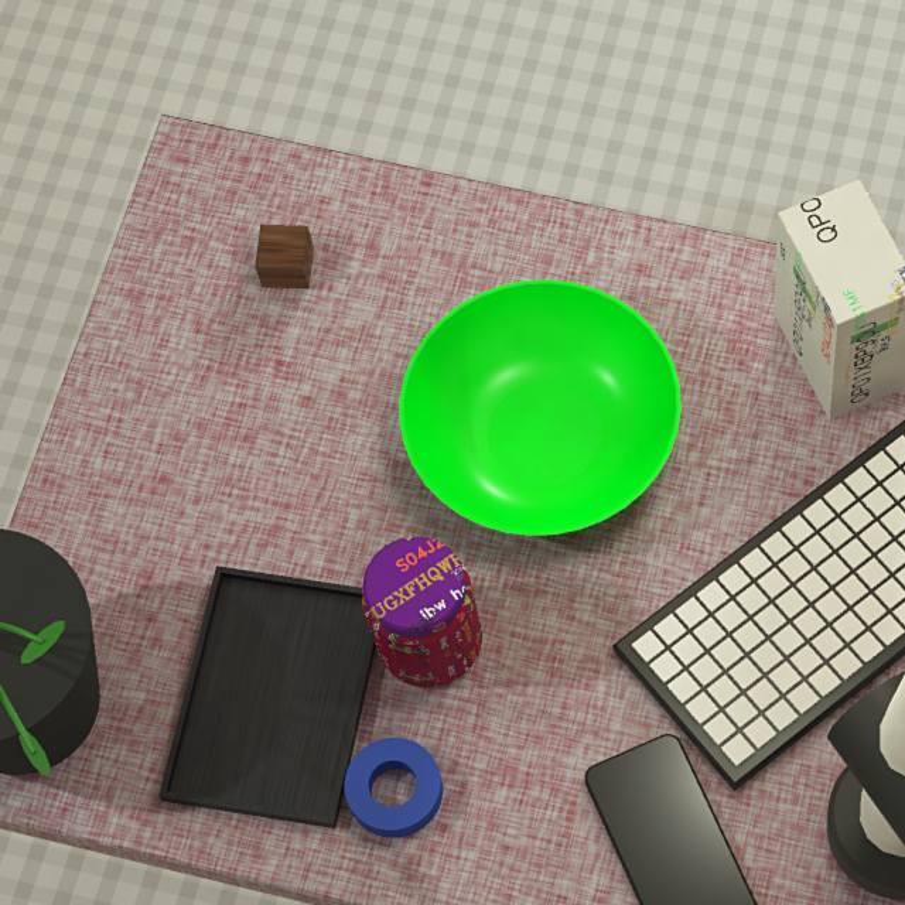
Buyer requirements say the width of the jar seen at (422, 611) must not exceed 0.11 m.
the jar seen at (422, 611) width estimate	0.07 m
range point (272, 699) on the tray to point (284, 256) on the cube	0.32 m
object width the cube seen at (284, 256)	0.04 m
